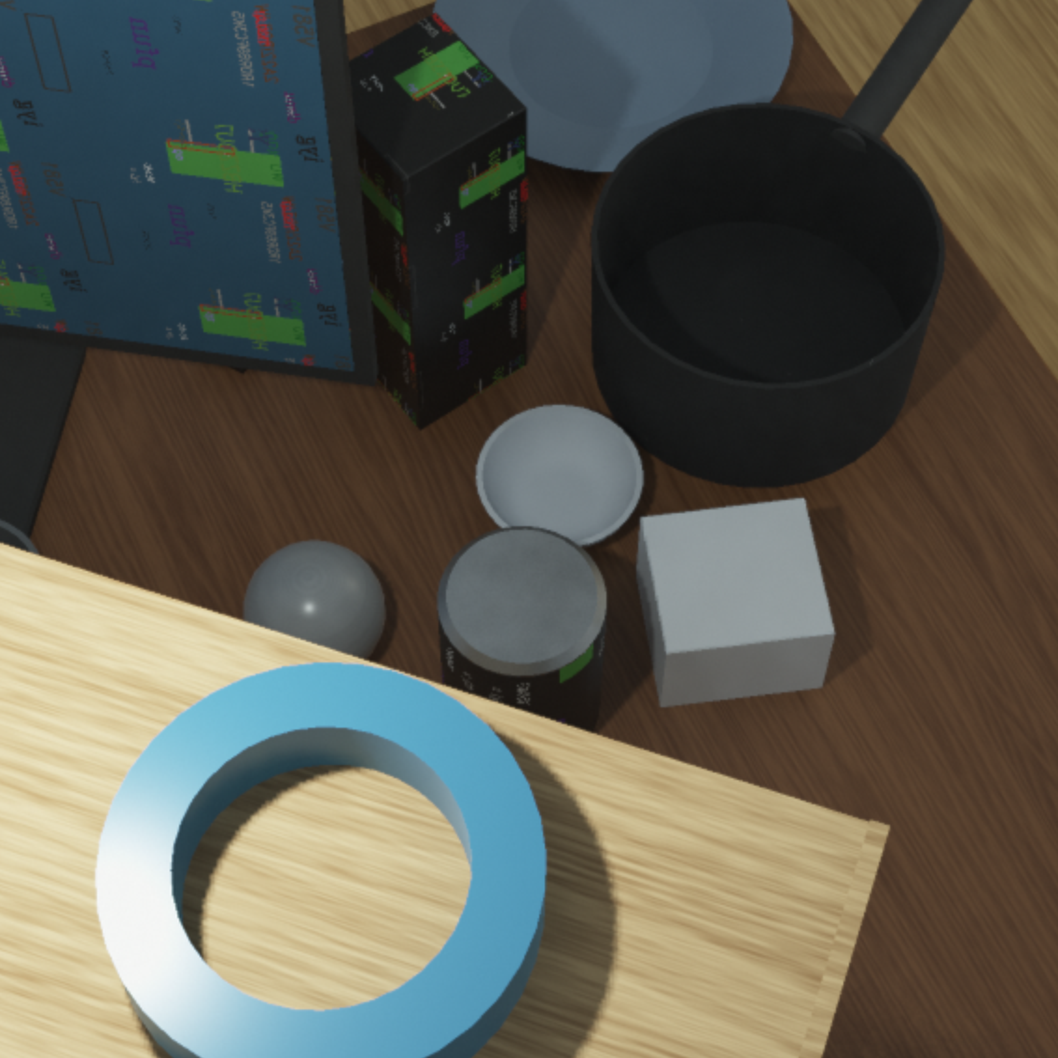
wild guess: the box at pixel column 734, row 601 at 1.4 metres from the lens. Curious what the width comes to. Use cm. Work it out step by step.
Depth: about 112.1 cm
Opposite edges: (644, 613), (824, 590)
Span in pixels = sqrt((824 - 644)^2 + (613 - 590)^2) = 181 px
Focal length: about 2440 px
Actual span = depth * span in pixels / focal length = 112.1 * 181 / 2440 = 8.3 cm
